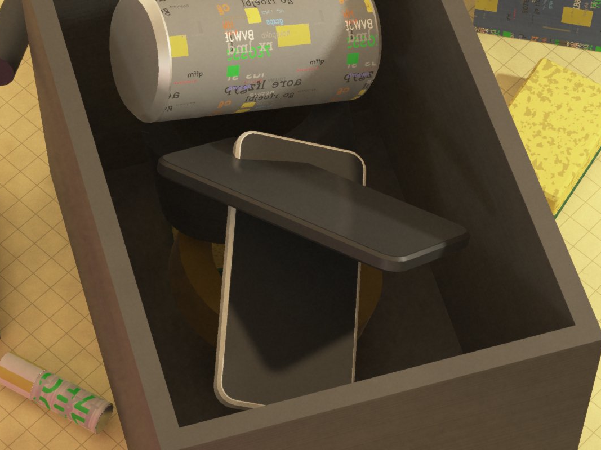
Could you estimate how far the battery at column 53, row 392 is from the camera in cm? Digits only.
118.8
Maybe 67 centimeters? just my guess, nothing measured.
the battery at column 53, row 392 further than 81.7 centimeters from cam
yes
